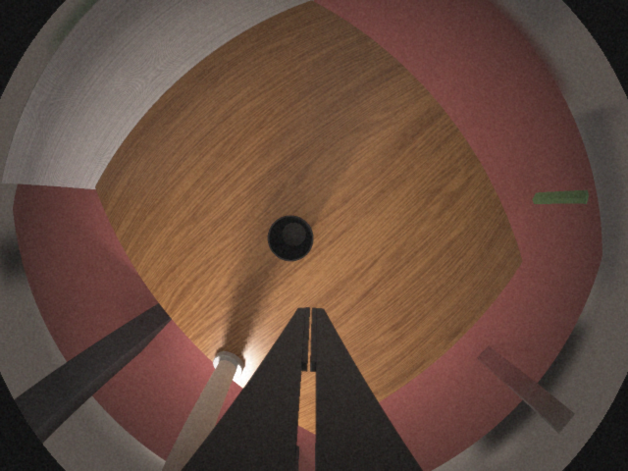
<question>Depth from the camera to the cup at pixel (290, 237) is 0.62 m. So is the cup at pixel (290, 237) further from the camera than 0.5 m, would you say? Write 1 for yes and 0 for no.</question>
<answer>1</answer>
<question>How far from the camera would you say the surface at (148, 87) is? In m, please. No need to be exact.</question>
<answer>The depth is 0.48 m.</answer>
